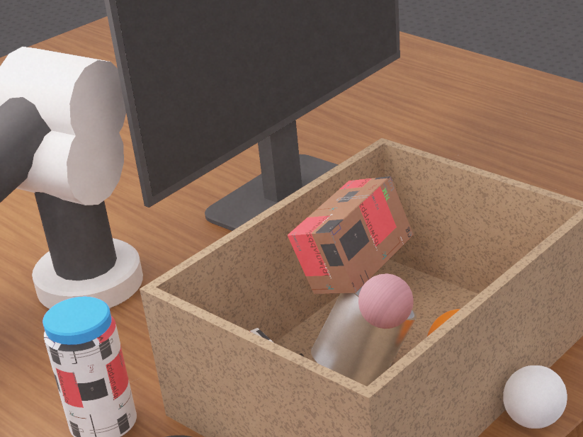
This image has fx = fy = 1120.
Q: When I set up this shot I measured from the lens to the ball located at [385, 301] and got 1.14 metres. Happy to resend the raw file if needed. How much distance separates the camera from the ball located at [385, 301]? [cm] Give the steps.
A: Distance = 114.0 cm (as stated)
So the depth is 114.0 cm.
